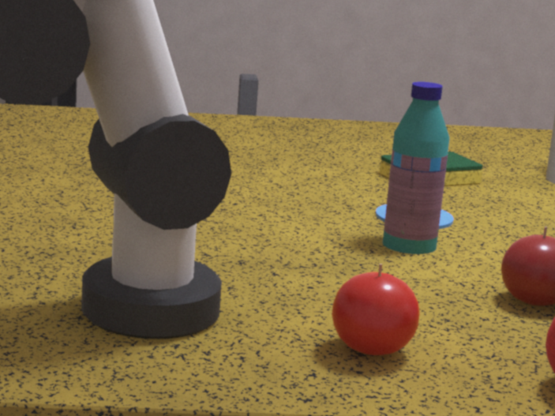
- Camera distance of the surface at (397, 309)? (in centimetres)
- The depth is 93.4 cm.
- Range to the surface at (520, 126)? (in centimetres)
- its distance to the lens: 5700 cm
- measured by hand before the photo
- About 448 cm, going by the photo. Is 5700 cm a typo?
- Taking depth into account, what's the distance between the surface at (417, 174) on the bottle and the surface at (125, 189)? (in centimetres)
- Estimated: 38 cm.
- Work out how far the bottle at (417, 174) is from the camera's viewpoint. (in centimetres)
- About 119.4 cm.
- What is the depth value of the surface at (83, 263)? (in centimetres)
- The surface at (83, 263) sits about 111.5 cm away.
